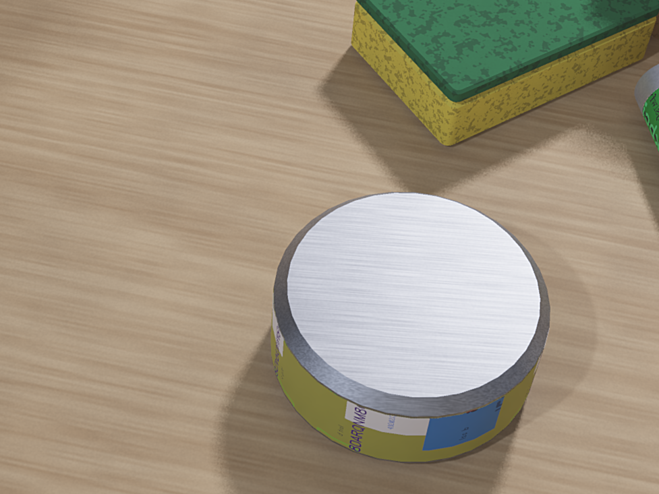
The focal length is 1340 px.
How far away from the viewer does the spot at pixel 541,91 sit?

498mm

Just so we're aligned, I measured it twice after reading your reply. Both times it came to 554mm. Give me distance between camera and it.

554mm

